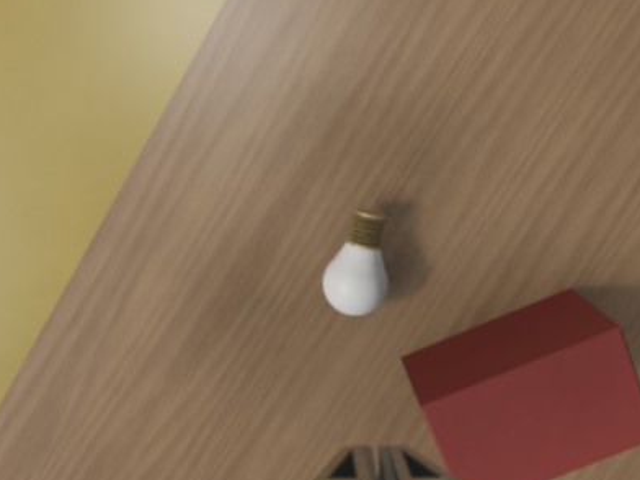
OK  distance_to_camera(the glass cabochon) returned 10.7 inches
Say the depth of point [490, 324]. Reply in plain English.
Along the camera's viewing axis, point [490, 324] is 12.5 inches out.
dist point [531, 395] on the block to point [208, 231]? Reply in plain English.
In the real scene, point [531, 395] on the block and point [208, 231] are separated by 5.7 inches, point to point.
